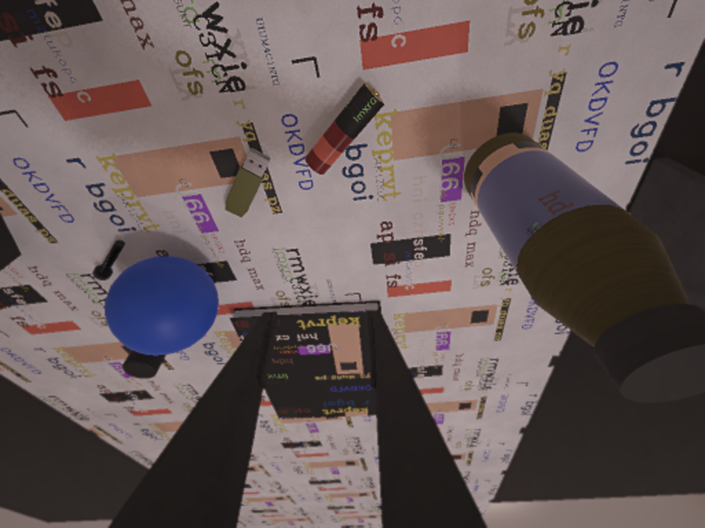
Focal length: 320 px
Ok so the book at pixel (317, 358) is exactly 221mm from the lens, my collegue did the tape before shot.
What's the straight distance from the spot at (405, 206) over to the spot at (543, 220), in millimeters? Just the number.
72
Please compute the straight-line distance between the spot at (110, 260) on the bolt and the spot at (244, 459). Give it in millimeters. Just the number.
155
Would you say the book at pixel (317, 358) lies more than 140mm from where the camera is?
yes
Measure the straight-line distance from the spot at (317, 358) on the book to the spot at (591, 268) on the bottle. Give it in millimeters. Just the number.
178
